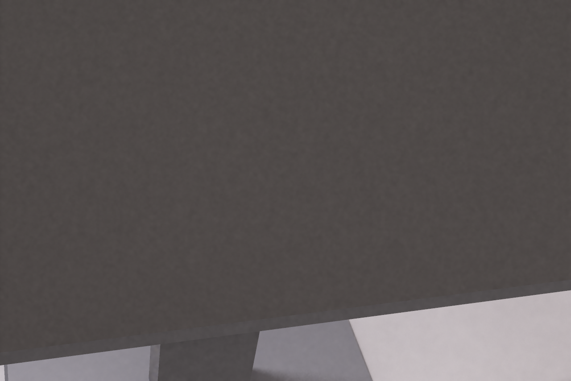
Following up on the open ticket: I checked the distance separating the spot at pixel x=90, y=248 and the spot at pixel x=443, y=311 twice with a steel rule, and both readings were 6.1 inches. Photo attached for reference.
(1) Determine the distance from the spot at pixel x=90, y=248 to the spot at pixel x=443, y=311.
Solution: 6.1 inches.
